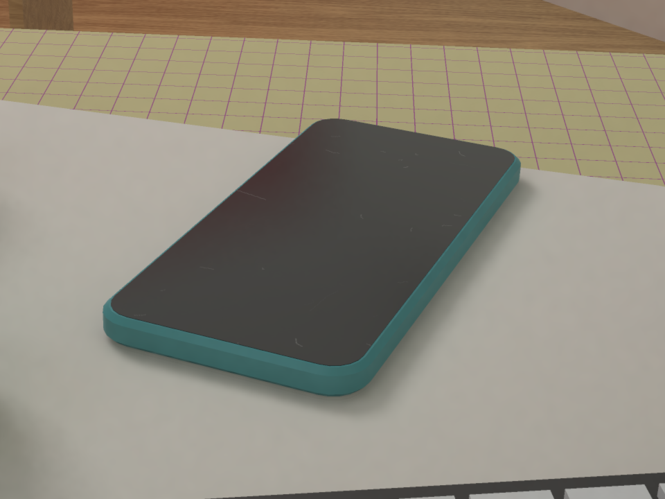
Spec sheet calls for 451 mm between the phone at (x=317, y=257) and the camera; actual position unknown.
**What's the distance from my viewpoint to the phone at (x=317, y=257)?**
385 mm

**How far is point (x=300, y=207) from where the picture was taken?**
412 mm

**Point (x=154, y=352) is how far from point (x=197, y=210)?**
82 mm

